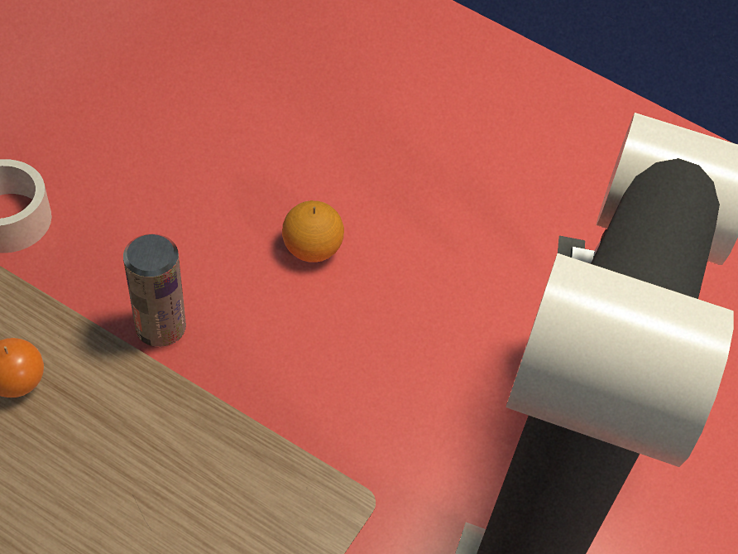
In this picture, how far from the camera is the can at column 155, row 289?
1107 mm.
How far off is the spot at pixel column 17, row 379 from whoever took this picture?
1109 mm.
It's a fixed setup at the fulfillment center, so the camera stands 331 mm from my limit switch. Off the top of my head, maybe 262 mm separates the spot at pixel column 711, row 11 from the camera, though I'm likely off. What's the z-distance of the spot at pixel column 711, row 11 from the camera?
2646 mm.
